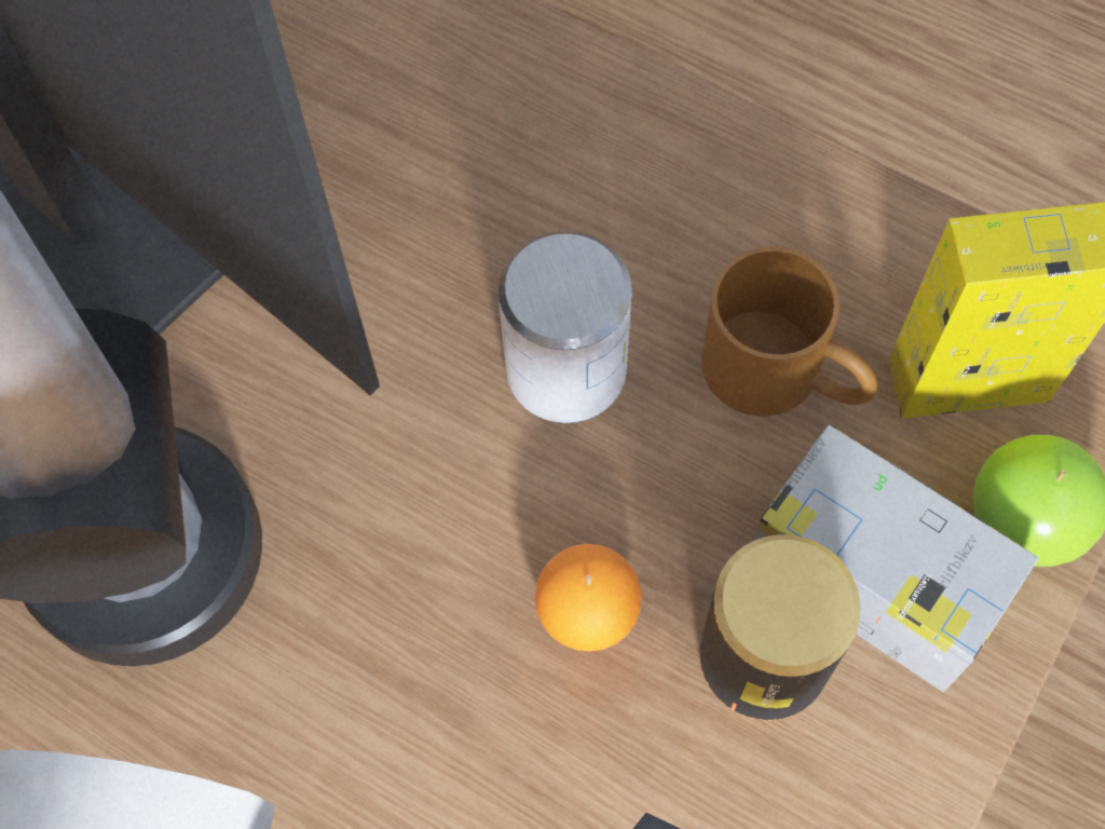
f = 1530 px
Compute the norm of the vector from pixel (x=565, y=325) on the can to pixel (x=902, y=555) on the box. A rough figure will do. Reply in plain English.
The distance is about 22 cm.
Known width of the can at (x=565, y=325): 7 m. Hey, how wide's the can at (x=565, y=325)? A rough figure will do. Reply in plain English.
Roughly 7 cm. The 7 m figure must have the wrong number or unit.
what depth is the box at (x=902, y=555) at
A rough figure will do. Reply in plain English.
The camera is 82 cm from the box at (x=902, y=555).
